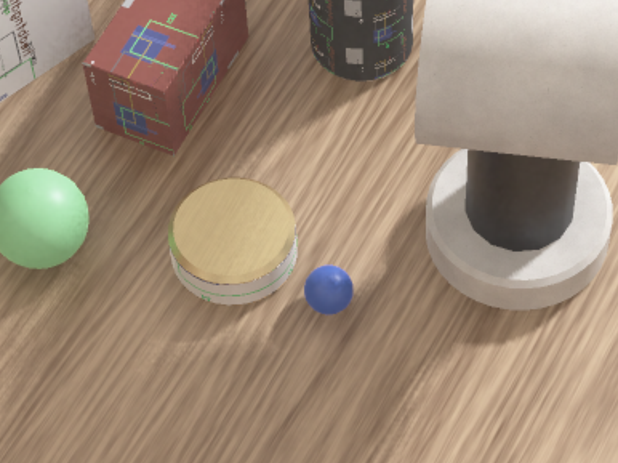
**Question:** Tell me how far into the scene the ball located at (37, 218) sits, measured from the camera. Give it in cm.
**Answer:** 132 cm.

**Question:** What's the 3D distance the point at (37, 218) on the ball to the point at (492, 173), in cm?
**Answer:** 30 cm.

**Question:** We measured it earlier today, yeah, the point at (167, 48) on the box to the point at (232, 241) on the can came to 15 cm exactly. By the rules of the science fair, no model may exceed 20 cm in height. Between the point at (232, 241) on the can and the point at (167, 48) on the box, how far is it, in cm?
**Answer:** 15 cm.

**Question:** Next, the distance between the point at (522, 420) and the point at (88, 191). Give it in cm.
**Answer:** 36 cm.

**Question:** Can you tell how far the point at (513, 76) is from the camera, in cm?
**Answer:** 102 cm.

